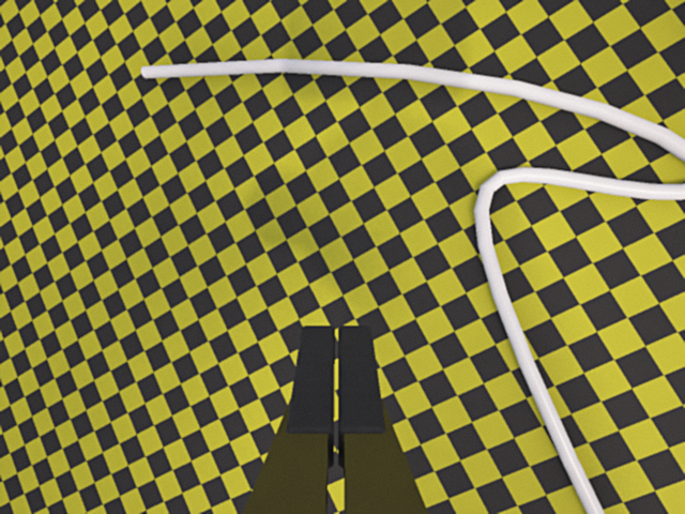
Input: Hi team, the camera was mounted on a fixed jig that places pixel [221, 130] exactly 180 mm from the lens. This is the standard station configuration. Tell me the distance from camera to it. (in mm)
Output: 180
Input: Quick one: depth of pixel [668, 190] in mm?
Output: 132
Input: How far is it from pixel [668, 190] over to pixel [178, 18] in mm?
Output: 214
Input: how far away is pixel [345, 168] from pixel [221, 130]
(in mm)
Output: 62
